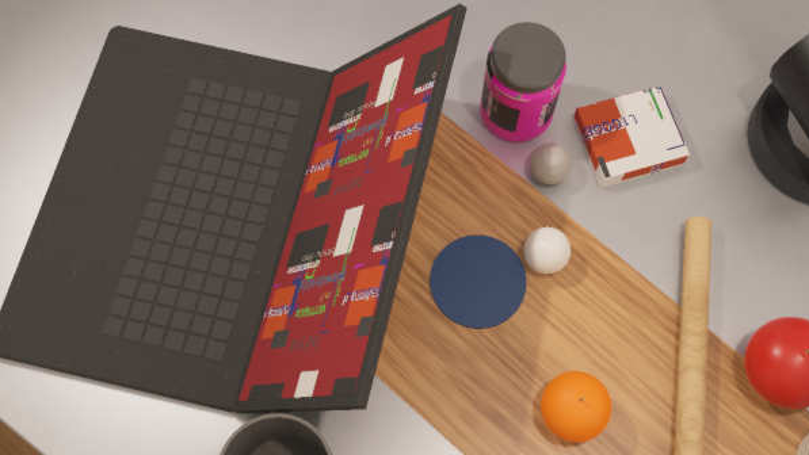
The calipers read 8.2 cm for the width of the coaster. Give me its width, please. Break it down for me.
True size = 8.2 cm (from the question)
Answer: 8.2 cm
